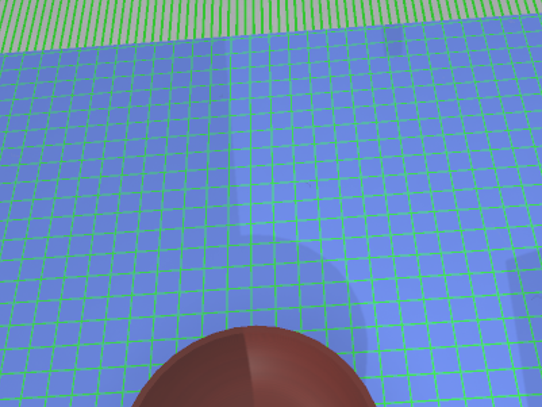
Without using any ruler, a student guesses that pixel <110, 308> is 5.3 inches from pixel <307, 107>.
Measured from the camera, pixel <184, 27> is 57.9 inches away.
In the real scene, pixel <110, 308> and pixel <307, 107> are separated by 6.3 inches, point to point.
